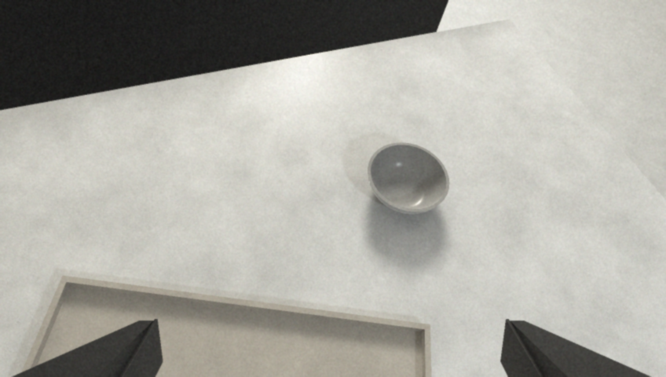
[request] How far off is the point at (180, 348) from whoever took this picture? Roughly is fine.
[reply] about 0.37 m
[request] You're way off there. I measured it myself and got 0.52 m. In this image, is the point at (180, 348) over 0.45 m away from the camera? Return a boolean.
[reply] true
